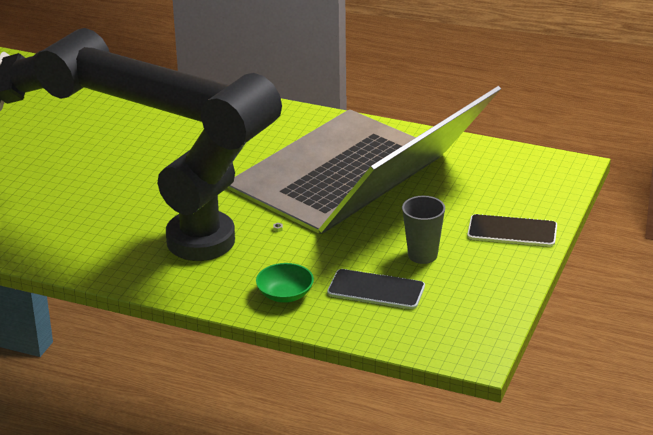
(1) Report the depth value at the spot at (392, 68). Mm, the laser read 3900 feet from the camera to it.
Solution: 3900 feet can't be right. It looks like about 16.3 feet.
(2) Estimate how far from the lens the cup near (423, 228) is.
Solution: approx. 9.2 feet
